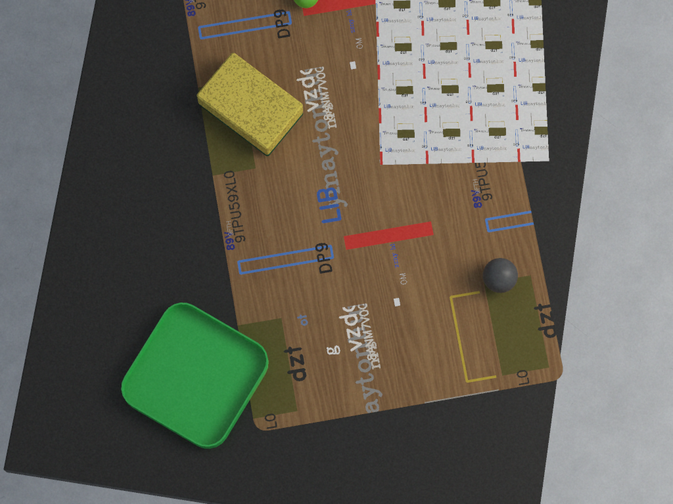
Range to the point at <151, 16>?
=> about 8.6 ft
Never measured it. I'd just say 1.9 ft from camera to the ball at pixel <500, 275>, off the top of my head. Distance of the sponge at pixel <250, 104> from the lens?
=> about 8.4 ft
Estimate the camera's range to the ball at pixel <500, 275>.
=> about 8.2 ft
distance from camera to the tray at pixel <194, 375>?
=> about 8.2 ft
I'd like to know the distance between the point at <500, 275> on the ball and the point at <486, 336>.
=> about 0.3 ft
